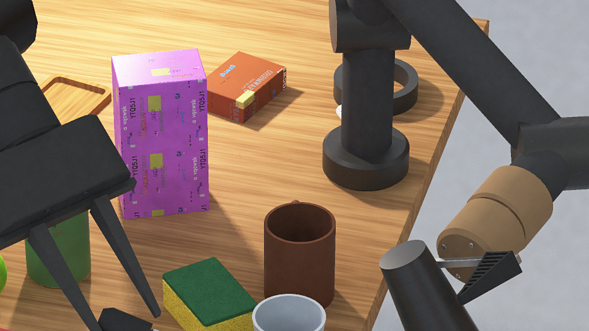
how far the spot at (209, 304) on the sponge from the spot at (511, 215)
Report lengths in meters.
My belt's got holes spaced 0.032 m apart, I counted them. 0.32 m
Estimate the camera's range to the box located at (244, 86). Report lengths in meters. 2.68 m
